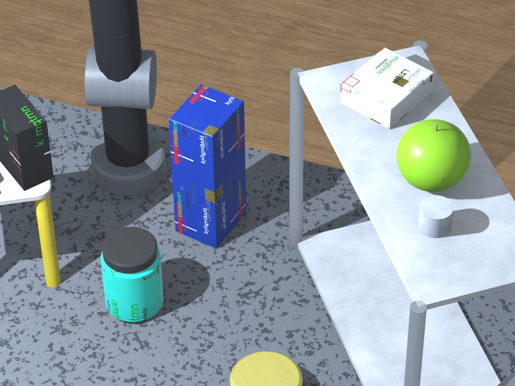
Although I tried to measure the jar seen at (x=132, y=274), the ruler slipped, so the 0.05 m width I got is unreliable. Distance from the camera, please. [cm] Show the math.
True size ≈ 7.0 cm
Edges: (103, 276), (161, 272)
Size in the image = √((161 − 103)² + (276 − 272)²) = 58 px
Focal length ≈ 1770 px
Depth = focal length × true size / size in the image = 1770 × 7.0 / 58 = 213.6 cm
